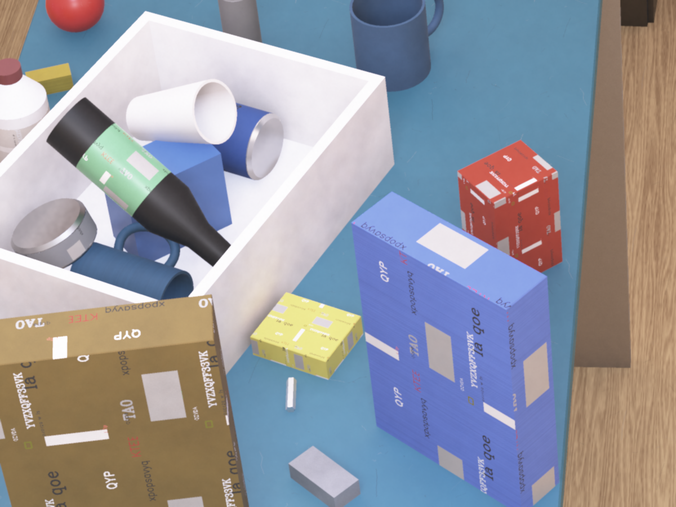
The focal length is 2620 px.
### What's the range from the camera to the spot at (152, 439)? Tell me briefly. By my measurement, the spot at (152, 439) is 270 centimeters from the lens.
The depth is 270 centimeters.

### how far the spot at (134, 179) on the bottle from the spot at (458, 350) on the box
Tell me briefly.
It comes to 51 centimeters.

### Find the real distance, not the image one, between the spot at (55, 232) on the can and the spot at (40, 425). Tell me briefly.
It comes to 46 centimeters.

